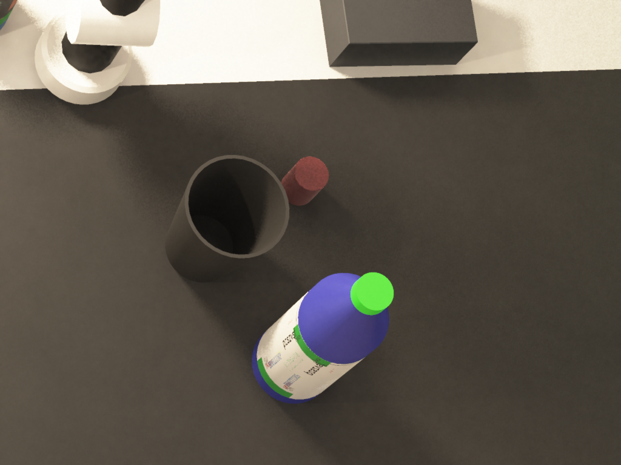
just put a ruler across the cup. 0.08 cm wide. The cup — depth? approx. 2.17 metres
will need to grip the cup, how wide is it 0.08 cm can't be right. It looks like about 0.08 metres.
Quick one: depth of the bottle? approx. 2.01 metres
